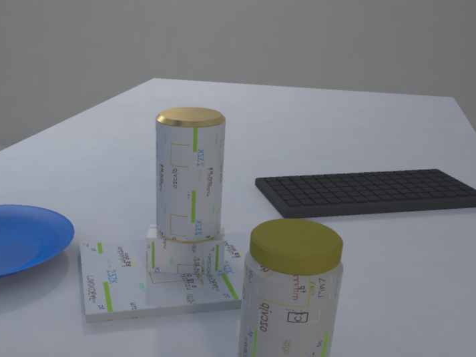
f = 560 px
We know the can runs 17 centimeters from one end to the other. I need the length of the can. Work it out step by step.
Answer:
Real size = 17.0 cm (from the question)
Answer: 17.0 cm
